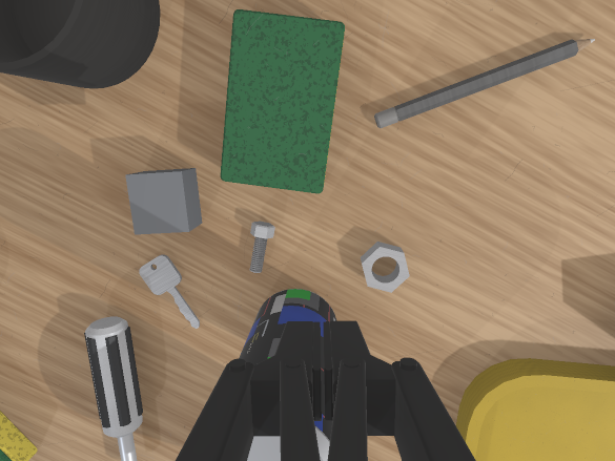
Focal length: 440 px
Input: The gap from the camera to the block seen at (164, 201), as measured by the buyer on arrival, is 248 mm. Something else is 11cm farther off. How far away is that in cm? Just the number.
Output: 35.8
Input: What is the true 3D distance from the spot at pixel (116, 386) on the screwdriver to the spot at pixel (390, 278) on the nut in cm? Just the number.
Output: 18.4
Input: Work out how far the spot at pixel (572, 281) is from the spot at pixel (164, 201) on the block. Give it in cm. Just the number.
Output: 24.9
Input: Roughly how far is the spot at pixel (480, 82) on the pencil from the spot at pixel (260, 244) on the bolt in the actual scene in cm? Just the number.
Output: 15.5
